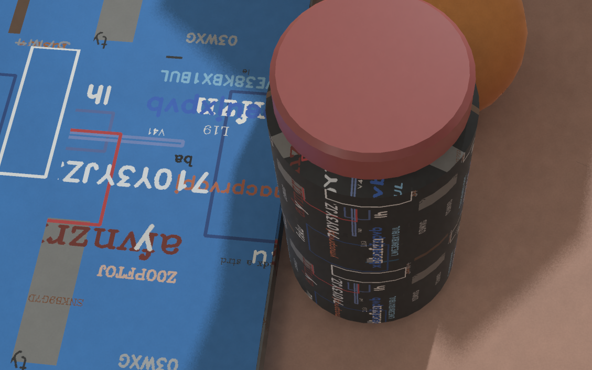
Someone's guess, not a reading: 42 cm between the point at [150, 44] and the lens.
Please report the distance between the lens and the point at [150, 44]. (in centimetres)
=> 48.4 centimetres.
